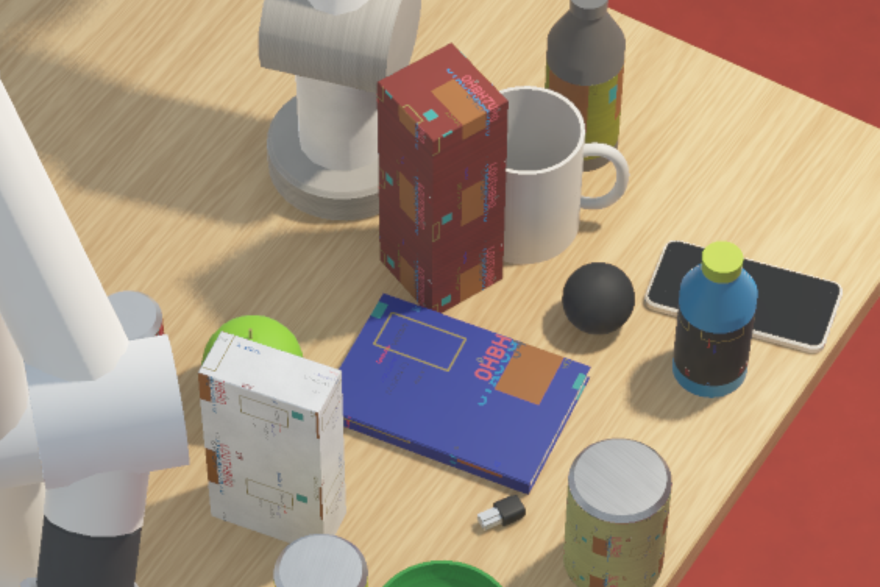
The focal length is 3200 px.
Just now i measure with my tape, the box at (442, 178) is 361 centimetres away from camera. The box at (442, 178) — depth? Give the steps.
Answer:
Distance ~ 361.0 cm (as stated)
So the depth is 361.0 cm.
